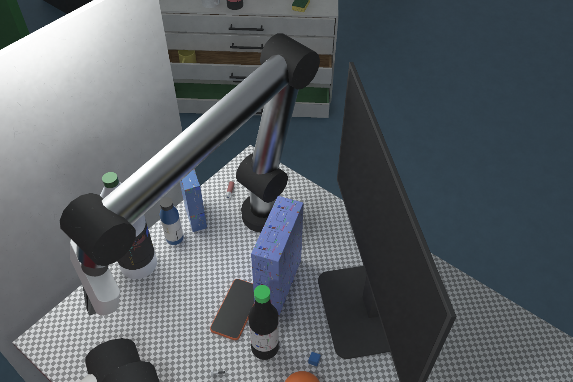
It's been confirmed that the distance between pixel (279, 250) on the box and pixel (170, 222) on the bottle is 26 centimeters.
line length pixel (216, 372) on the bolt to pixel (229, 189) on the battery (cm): 38.9
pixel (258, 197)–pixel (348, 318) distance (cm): 27.4
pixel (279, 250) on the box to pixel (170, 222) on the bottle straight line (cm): 26
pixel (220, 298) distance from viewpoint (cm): 105.2
